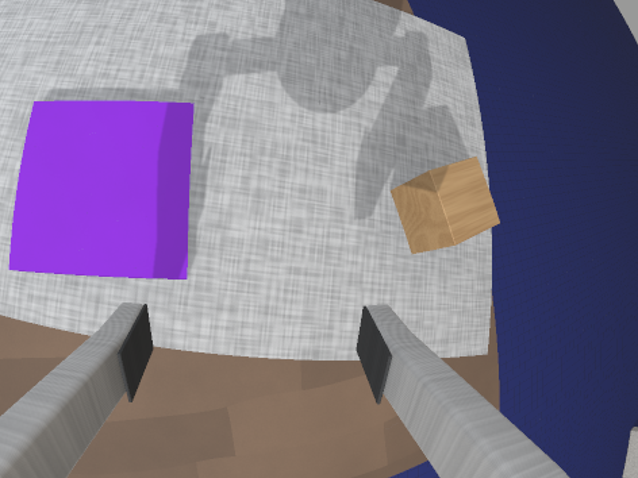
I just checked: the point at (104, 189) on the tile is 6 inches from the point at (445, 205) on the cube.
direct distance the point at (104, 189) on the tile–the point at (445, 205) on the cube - 6 inches.
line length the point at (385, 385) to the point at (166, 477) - 4.5 inches.
